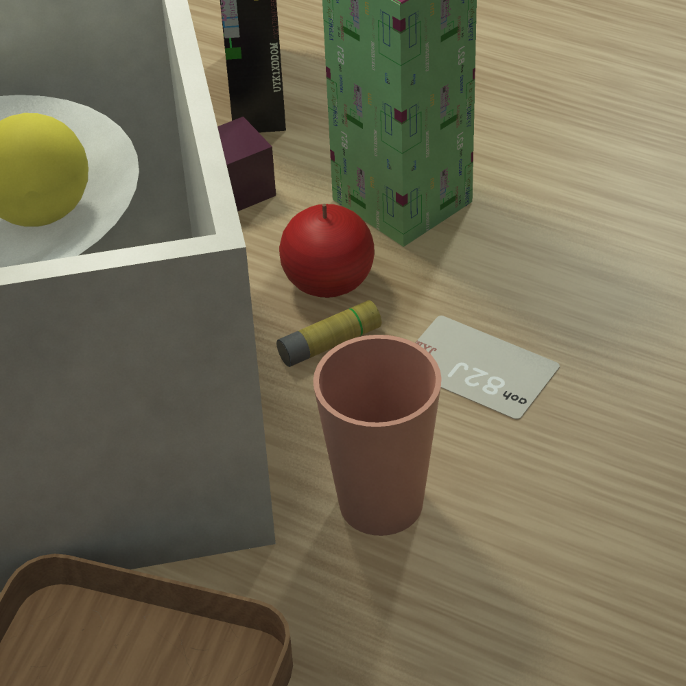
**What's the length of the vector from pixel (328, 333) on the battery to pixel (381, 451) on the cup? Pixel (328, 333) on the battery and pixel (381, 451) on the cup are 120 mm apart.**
120 mm

